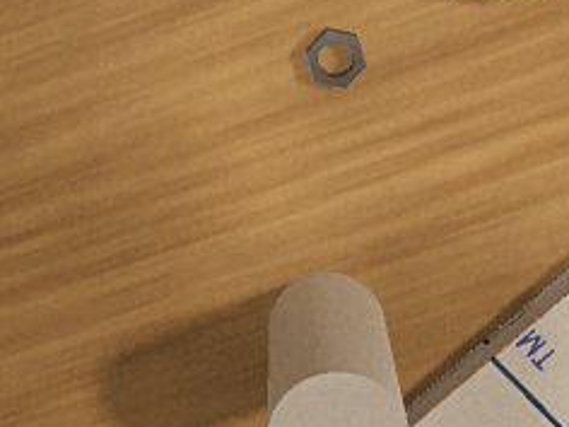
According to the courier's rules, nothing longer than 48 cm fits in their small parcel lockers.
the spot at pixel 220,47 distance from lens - 41.3 cm
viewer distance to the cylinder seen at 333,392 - 35.1 cm
